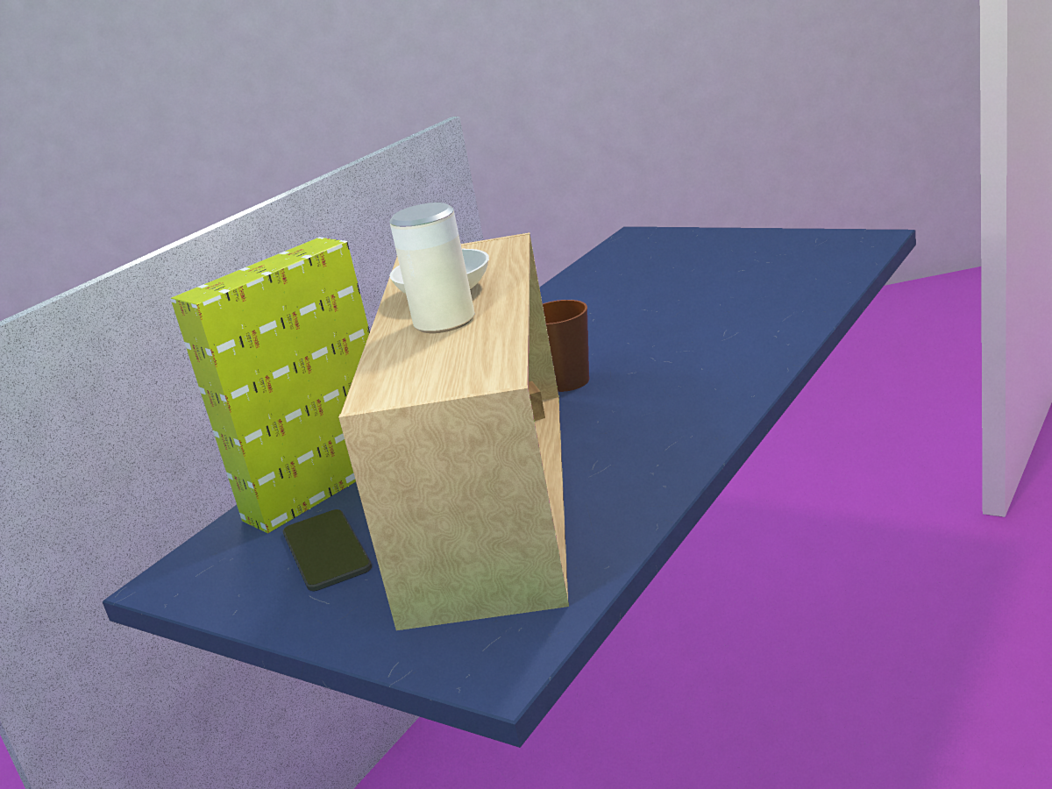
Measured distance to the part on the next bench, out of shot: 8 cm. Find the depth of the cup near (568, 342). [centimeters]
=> 152
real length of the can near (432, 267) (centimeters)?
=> 13.2
